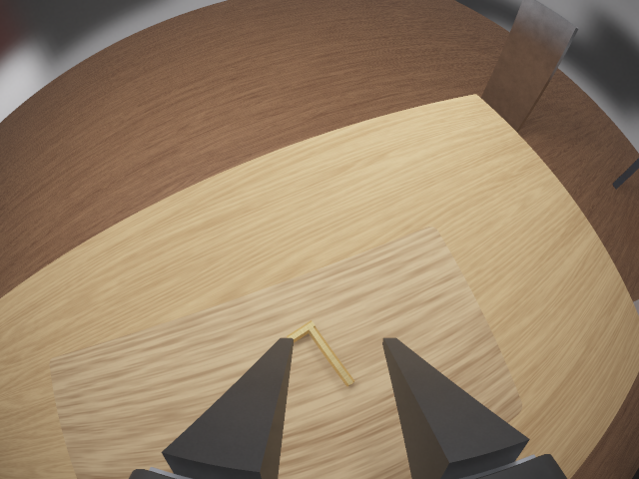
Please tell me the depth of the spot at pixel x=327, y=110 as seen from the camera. 167.1 centimetres.
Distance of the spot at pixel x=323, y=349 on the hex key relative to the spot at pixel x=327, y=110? 168.5 centimetres.
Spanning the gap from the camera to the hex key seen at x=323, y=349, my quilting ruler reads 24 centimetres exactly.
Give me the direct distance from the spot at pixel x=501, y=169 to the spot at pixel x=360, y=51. 209.2 centimetres.
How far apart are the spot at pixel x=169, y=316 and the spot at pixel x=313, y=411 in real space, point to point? 16.9 centimetres.
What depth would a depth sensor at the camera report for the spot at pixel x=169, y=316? 25.7 centimetres.
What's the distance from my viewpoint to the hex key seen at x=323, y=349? 24 centimetres.
